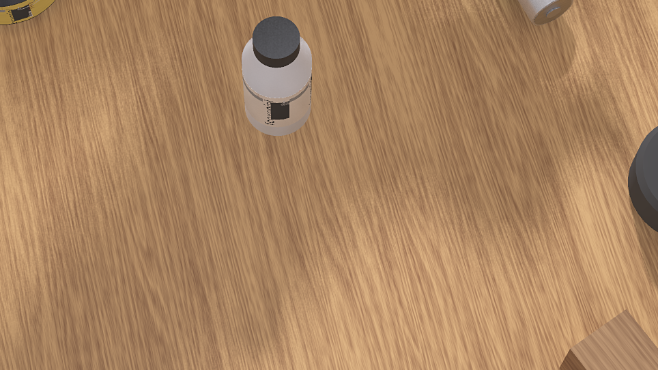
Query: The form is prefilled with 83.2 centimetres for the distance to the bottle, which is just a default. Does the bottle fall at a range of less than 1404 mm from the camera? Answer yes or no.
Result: Yes.
